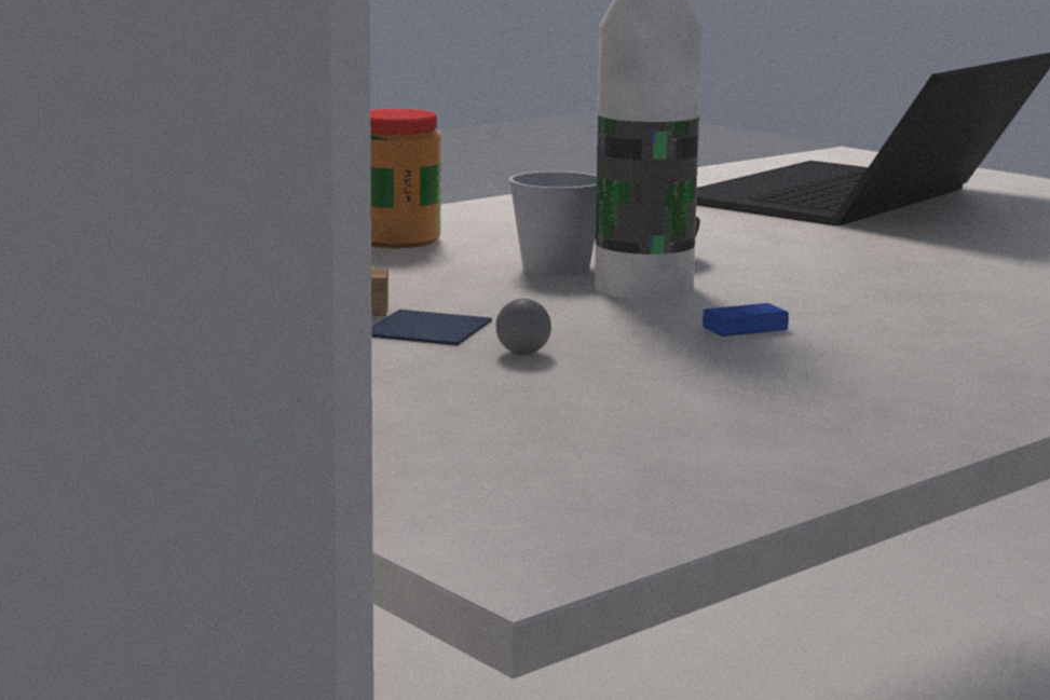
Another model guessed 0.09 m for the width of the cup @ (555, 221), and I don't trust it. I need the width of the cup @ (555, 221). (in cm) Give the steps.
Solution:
Distance ≈ 160.3 cm
Edges: (516, 223), (595, 223)
Size in pixels = 595 − 516 = 79 px
Focal length ≈ 1760 px
Real size = distance × size in pixels / focal length = 160.3 × 79 / 1760 = 7.2 cm
